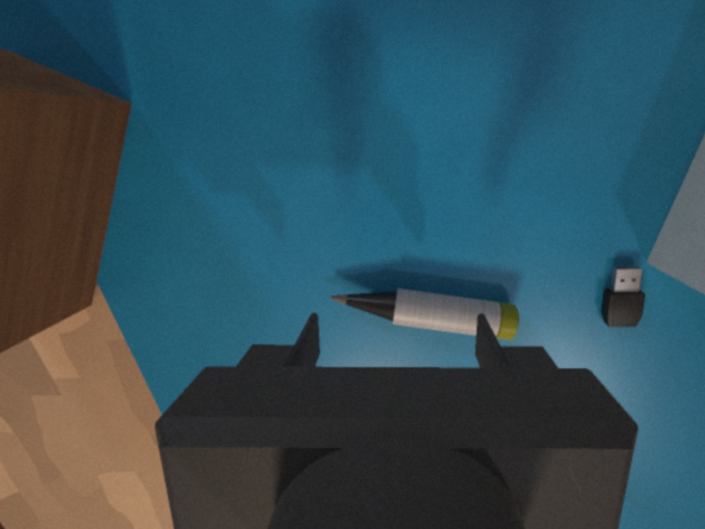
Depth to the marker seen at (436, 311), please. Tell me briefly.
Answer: About 19 centimetres.
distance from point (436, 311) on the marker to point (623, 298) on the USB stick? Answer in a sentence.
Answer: The distance is about 9.1 centimetres.
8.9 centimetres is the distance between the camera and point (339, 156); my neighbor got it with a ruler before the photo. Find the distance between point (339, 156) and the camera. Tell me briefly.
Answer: Depth: 8.9 centimetres.
